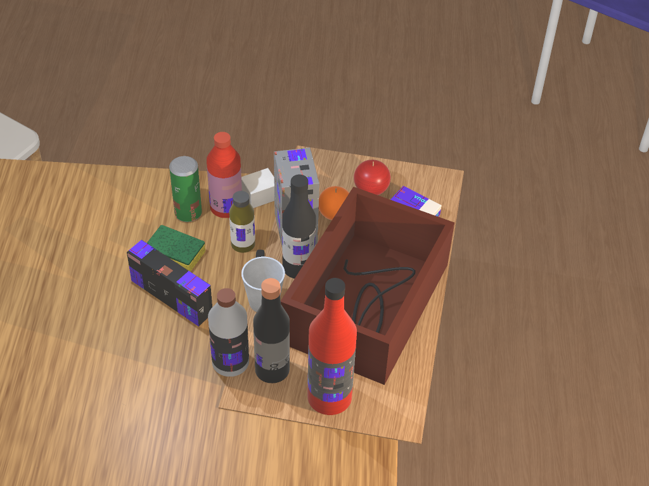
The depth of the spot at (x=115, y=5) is 3.96m.
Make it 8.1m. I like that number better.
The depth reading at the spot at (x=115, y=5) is 3.96m.
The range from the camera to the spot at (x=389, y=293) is 2.07m.
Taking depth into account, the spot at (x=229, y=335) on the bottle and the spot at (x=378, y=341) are 0.25m apart.
